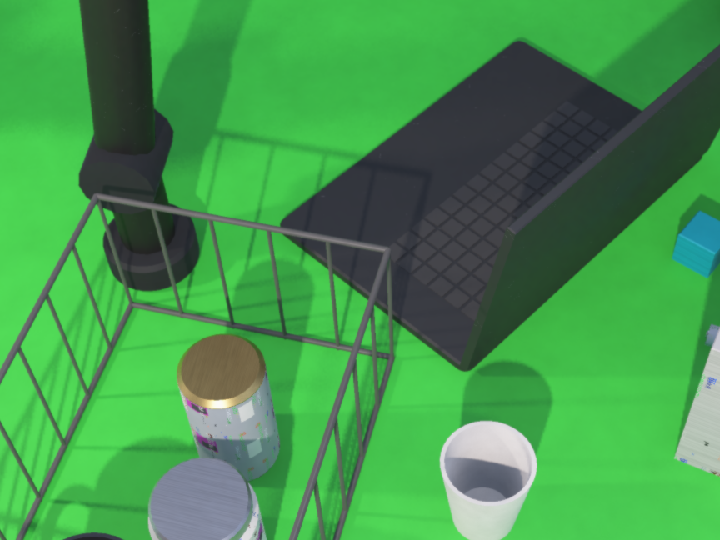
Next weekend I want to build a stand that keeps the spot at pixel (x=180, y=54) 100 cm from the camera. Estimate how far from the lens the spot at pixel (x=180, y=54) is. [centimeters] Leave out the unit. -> 127.6
